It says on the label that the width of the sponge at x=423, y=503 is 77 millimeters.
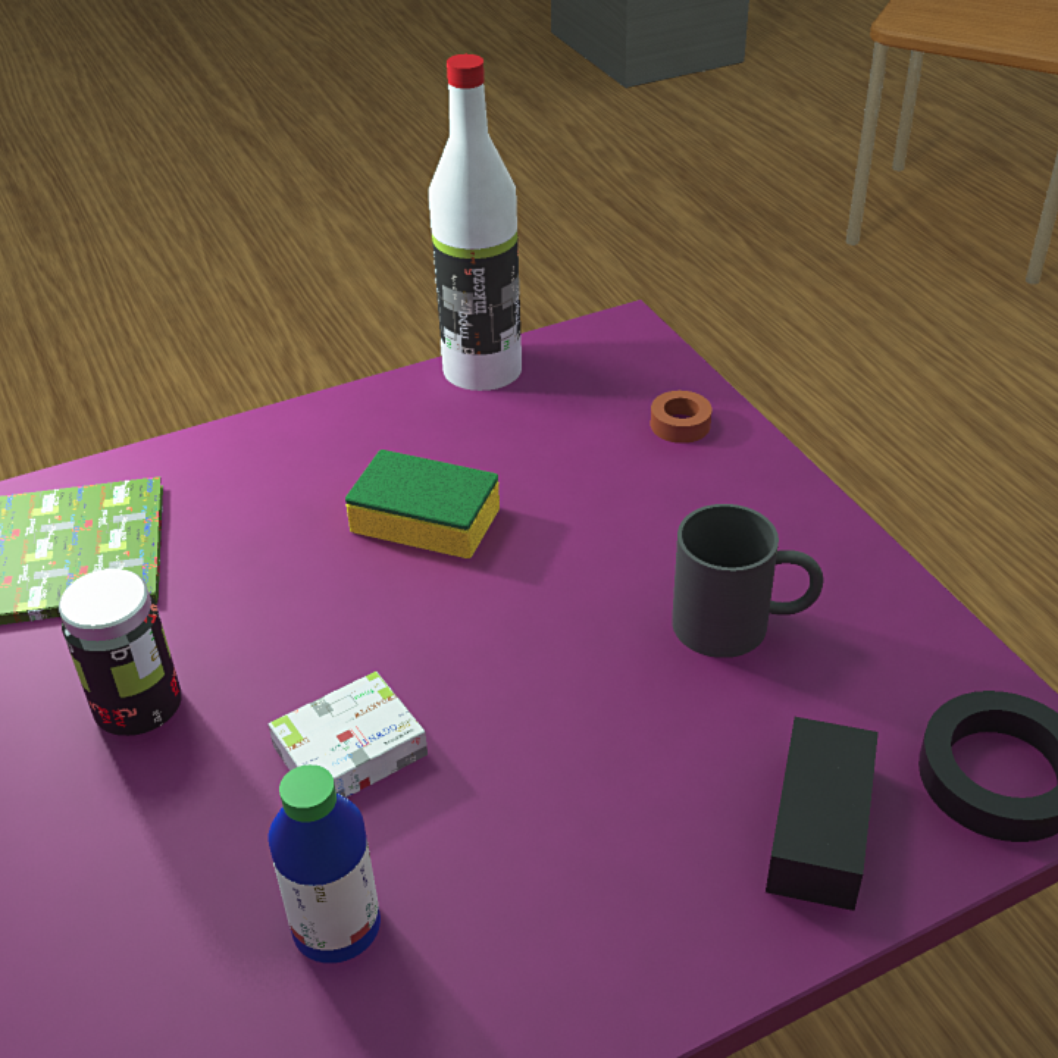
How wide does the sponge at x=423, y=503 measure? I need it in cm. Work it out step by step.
Real size ~ 7.7 cm, as given
So the width is 7.7 cm.
